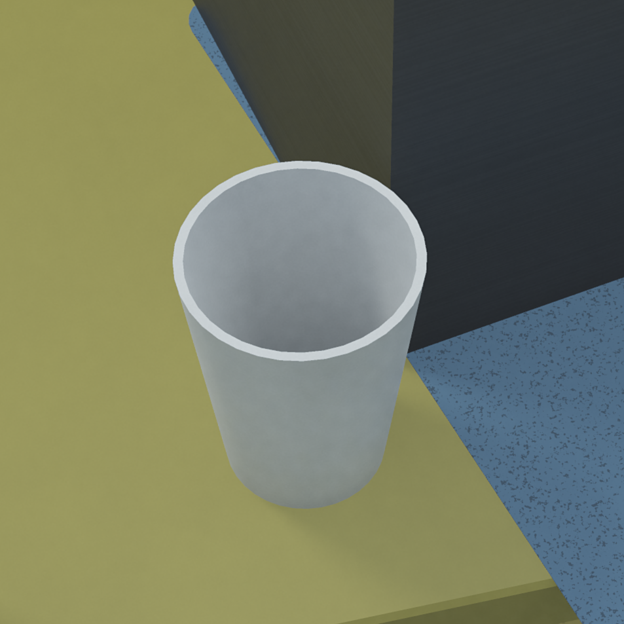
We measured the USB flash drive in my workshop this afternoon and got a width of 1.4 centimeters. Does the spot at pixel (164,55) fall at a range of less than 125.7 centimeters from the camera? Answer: Yes
